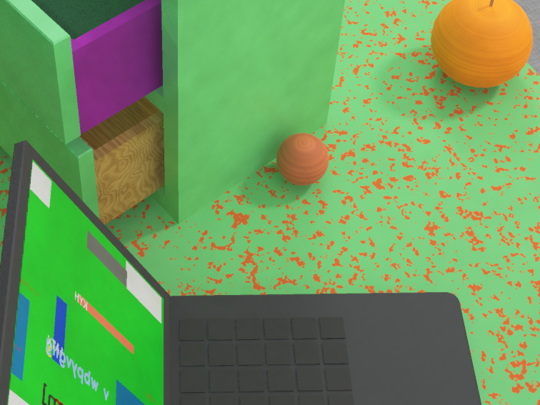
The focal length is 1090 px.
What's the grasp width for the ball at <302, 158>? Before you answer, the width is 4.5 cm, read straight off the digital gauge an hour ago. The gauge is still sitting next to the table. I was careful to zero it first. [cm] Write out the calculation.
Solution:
Actual span = 4.5 cm, as given
No estimate is needed, so the answer is 4.5 cm.
